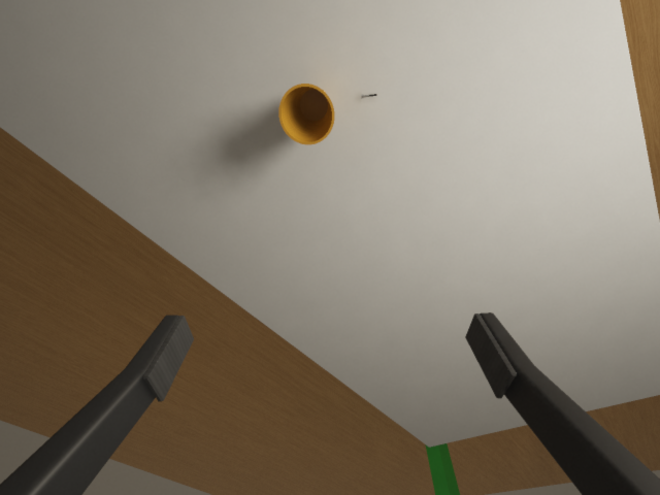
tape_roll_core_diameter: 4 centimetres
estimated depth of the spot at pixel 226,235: 55 centimetres
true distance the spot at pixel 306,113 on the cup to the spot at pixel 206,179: 21 centimetres
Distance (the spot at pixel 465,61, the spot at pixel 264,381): 226 centimetres
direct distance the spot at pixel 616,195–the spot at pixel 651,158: 99 centimetres
